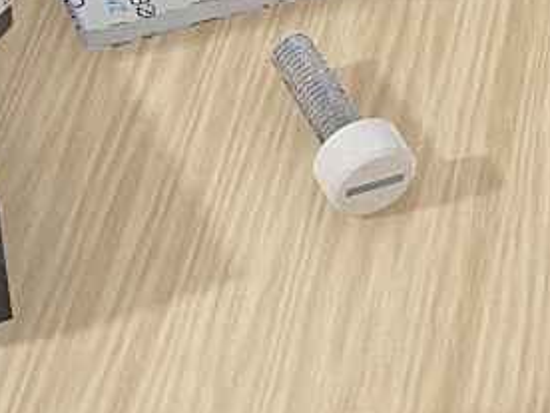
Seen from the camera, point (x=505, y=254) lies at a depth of 61.7 cm.
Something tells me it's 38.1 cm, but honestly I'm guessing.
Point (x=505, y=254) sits 61.7 cm from the camera.
